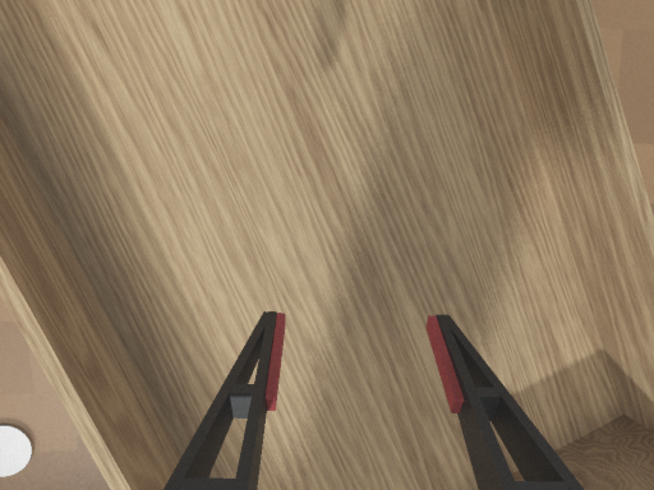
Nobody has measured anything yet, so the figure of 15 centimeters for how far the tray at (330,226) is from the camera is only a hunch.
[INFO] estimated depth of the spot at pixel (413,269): 18.6 centimeters
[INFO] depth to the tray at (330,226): 17.8 centimeters
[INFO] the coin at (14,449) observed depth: 16.8 centimeters
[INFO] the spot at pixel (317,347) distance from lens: 18.2 centimeters
